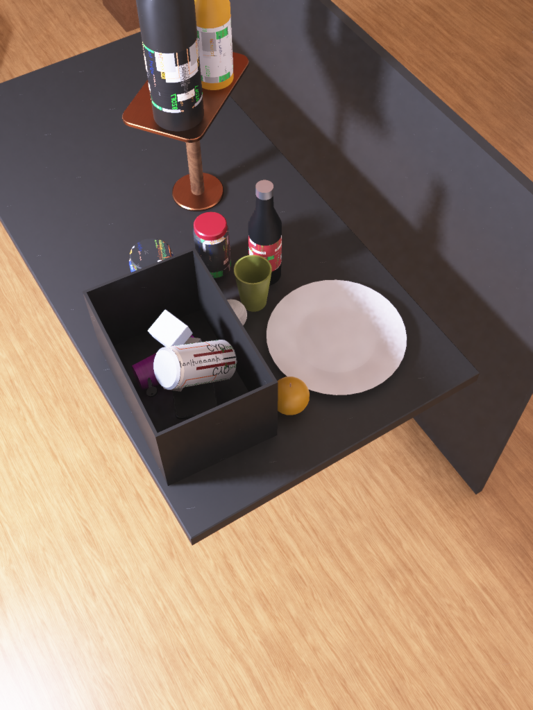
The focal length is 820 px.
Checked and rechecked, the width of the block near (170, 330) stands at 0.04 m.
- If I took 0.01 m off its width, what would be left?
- 0.03 m
